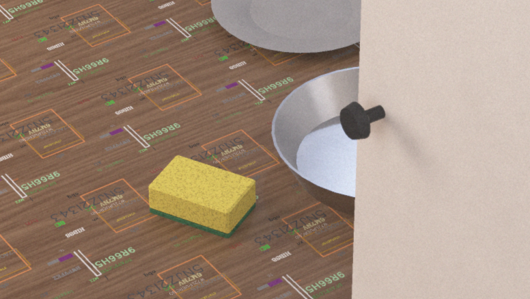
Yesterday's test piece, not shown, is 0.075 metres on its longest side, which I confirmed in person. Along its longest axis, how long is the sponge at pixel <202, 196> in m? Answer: 0.11
